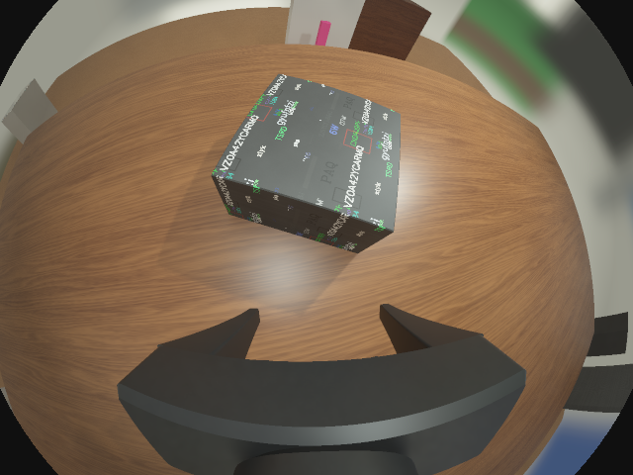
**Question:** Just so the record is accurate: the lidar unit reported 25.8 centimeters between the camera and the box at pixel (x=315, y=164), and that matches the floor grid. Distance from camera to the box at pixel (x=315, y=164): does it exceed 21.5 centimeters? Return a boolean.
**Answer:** True

